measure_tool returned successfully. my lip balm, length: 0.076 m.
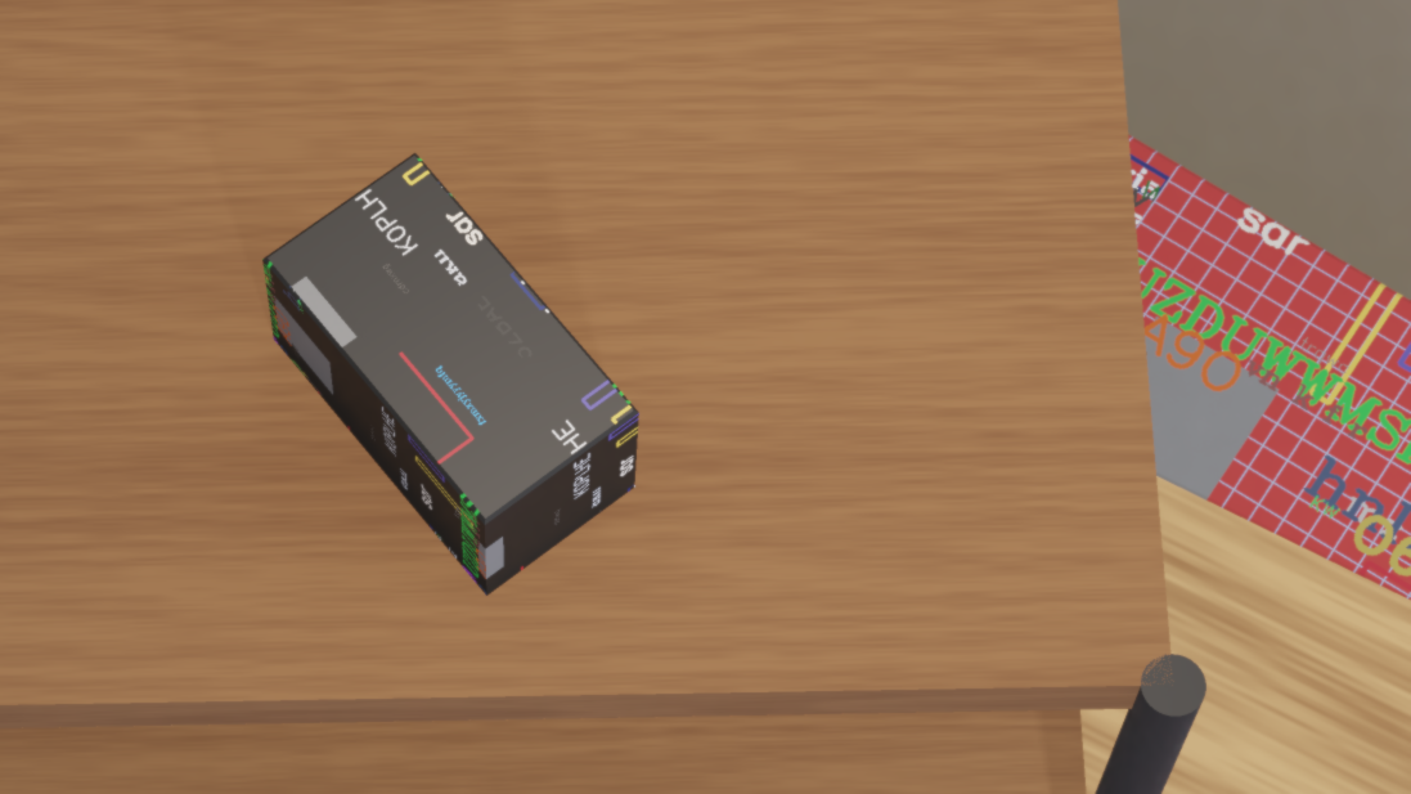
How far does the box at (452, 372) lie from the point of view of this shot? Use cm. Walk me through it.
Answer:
Real span ~ 8.5 cm
Endpoints: (324, 216), (581, 526)
Apparent span = sqrt((581 - 324)**2 + (526 - 216)**2) = 403 px
Focal length ~ 4240 px
Depth = focal length * real span / apparent span = 4240 * 8.5 / 403 = 89.4 cm
